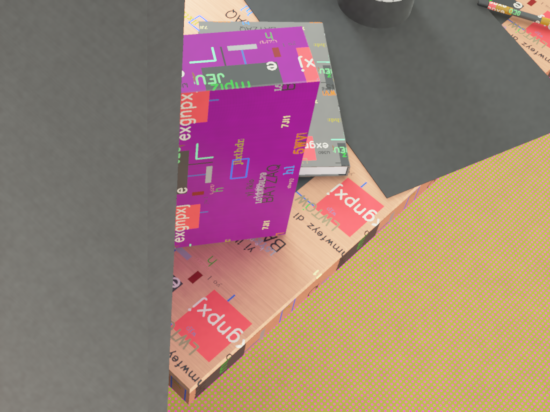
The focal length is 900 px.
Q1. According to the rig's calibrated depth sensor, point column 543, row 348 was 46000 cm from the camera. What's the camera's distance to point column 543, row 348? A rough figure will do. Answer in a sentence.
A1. 46000 cm can't be right. It looks like about 185 cm.

